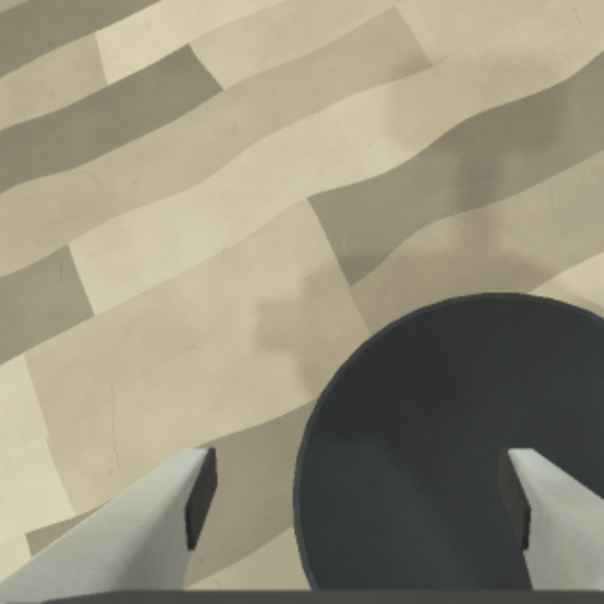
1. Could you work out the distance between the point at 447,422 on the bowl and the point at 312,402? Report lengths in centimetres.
approximately 7 cm
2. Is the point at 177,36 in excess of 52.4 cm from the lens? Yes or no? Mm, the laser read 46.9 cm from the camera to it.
no
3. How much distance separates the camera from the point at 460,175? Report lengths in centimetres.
approximately 37.6 cm
